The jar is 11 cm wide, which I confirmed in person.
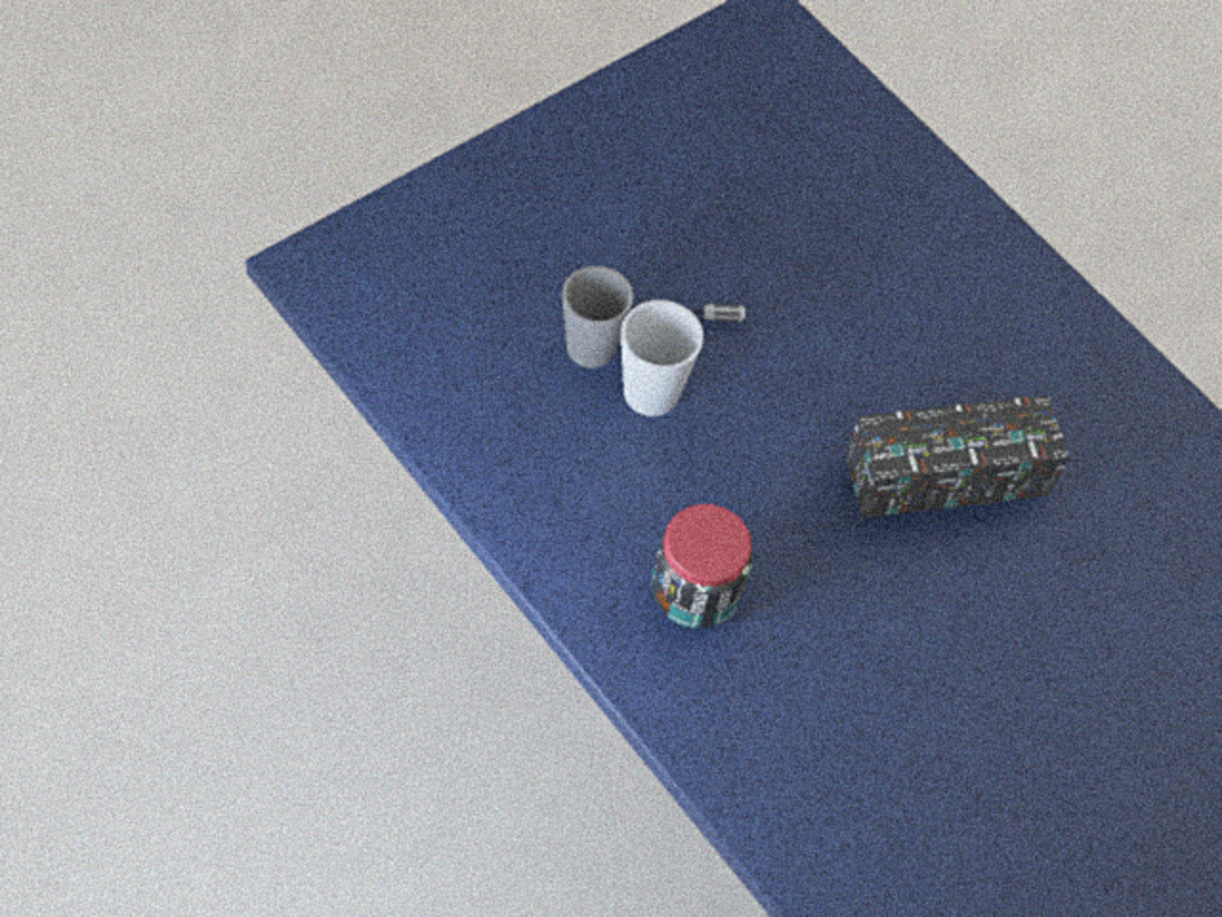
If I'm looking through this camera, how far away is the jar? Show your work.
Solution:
True size ≈ 11.0 cm (from the question)
Endpoints: (657, 556), (747, 575)
Size in pixels = √((747 - 657)² + (575 - 556)²) = 92 px
Focal length ≈ 2060 px
Depth = focal length · true size / size in pixels = 2060 · 11.0 / 92 = 246.3 cm
